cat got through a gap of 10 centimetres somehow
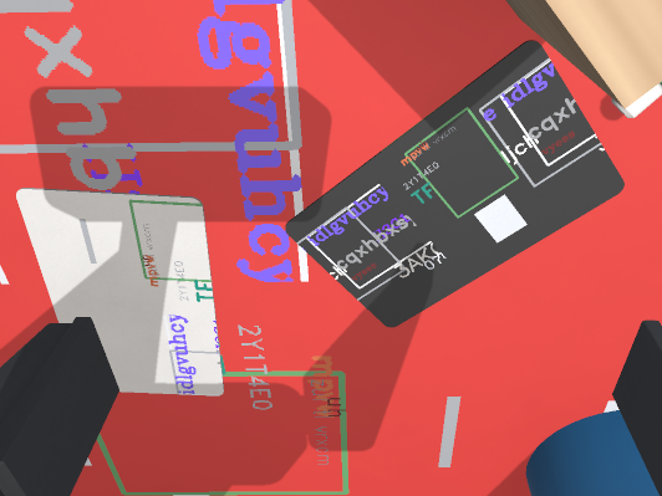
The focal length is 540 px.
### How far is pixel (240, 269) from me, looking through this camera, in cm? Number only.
17.5

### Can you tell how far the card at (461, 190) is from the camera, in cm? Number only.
15.5

